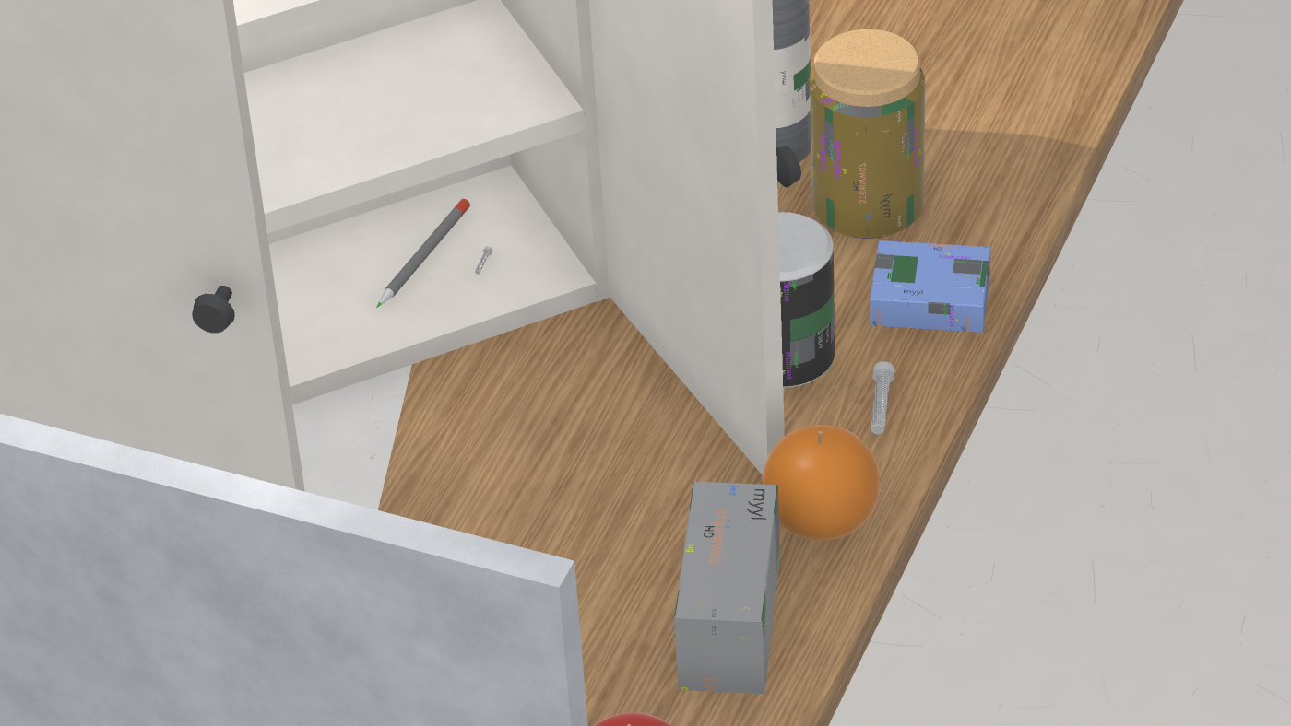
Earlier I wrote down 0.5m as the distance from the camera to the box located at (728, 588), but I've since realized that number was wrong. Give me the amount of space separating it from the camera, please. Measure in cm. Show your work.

True size ≈ 6.4 cm
Endpoints: (680, 581), (775, 592)
Size in the image = √((775 − 680)² + (592 − 581)²) = 96 px
Focal length ≈ 3790 px
Depth = focal length × true size ÷ size in the image = 3790 × 6.4 ÷ 96 = 252.7 cm
